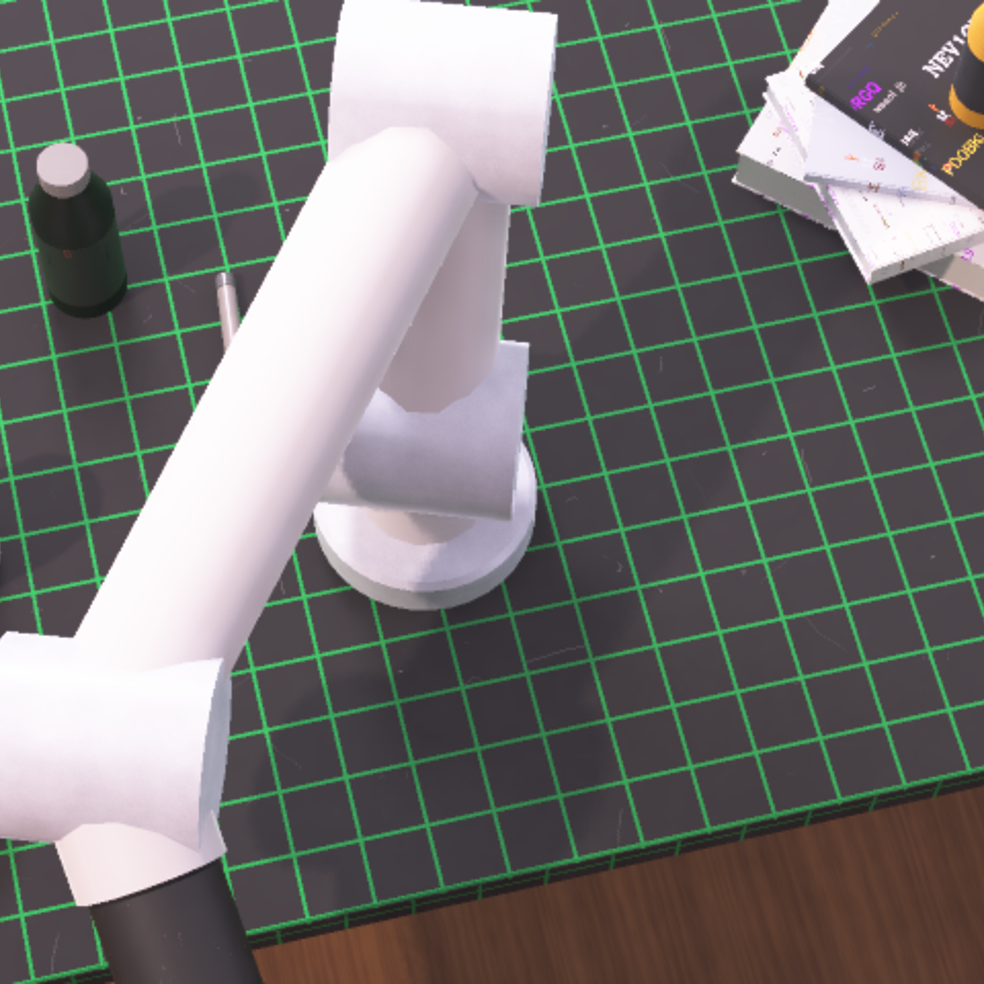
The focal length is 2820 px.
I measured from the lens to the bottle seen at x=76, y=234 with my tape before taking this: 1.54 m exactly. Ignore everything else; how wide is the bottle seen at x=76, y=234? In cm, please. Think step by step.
Distance from the camera ≈ 154.0 cm (as stated)
Endpoints: (36, 238), (115, 222)
Span in the image = √((115 − 36)² + (238 − 222)²) = 81 px
Actual span = distance from the camera × span in the image ÷ focal length = 154.0 × 81 ÷ 2820 = 4.4 cm
